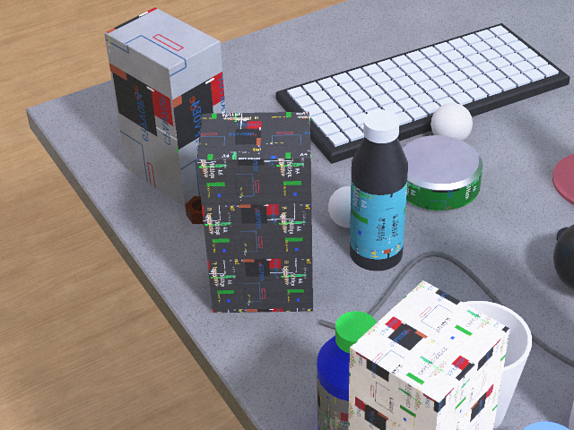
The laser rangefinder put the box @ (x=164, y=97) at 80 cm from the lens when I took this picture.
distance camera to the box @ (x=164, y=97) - 80 cm.
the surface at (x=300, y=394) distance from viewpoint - 71.6 cm.
